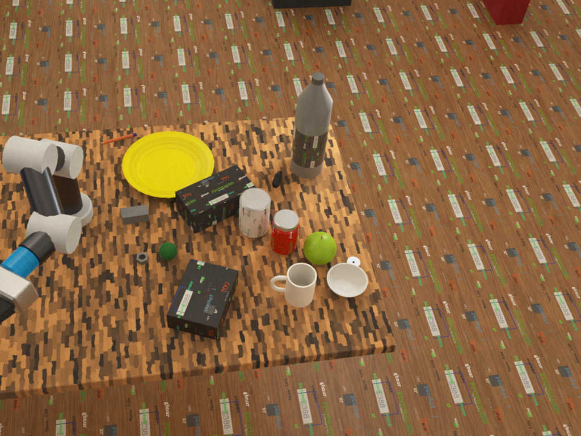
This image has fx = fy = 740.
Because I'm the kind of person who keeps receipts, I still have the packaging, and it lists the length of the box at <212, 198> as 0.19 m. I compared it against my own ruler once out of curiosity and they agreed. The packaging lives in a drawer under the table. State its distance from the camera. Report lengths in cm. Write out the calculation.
Real size = 19.0 cm, as given
Edge pixels: (180, 214), (251, 181)
Size in the image = √((251 − 180)² + (214 − 181)²) = 78 px
Distance = focal length × real size / size in the image = 740 × 19.0 / 78 = 180.3 cm
